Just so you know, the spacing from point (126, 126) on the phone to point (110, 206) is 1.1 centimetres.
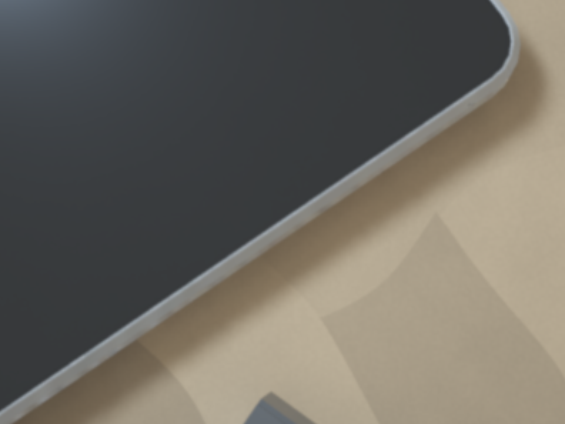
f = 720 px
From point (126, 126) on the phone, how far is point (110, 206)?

1.1 centimetres

